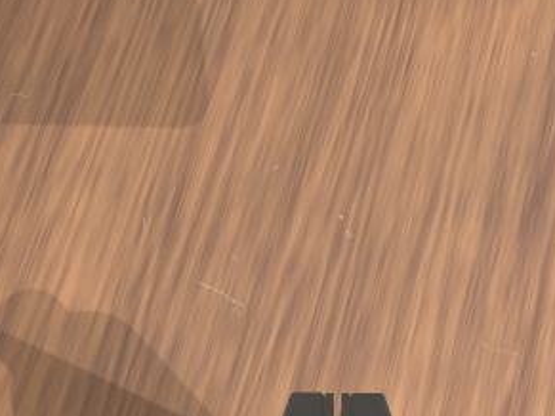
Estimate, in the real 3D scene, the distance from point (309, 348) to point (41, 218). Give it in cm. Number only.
13.3
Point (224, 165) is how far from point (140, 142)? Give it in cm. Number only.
4
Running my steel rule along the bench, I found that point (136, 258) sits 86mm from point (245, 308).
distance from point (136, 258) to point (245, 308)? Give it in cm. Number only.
8.6
